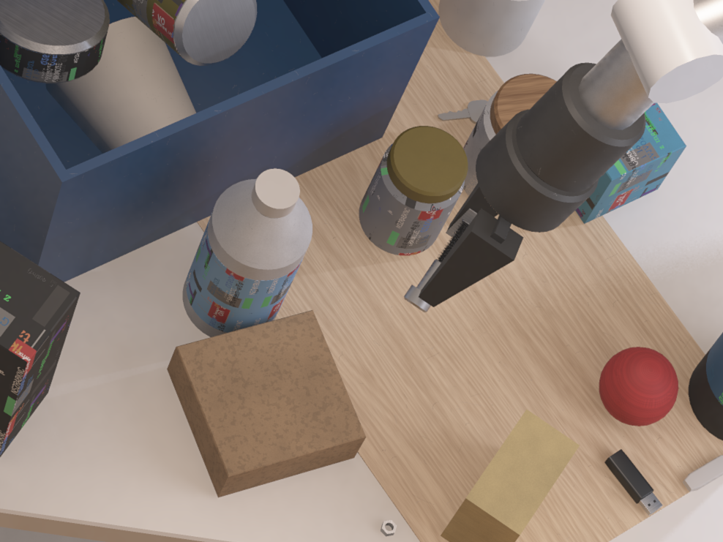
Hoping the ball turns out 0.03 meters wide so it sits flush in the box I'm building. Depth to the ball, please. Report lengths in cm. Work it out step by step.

Physical size ≈ 5.6 cm
Endpoints: (598, 386), (677, 386)
Size in the image = 677 − 598 = 79 px
Focal length ≈ 2910 px
Depth = focal length × physical size ÷ size in the image = 2910 × 5.6 ÷ 79 = 206.3 cm
